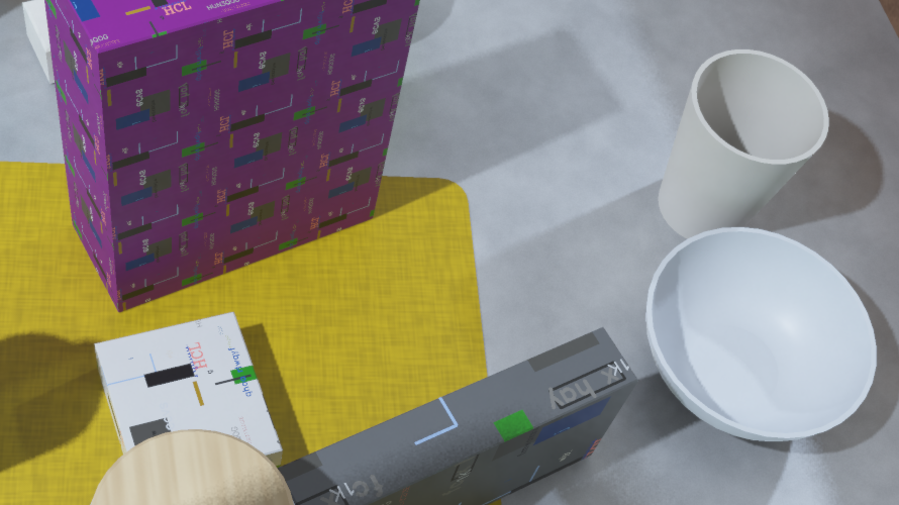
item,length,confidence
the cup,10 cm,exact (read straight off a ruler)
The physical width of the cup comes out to 7 cm.
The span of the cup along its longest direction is 10 cm.
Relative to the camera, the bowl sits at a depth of 77 cm.
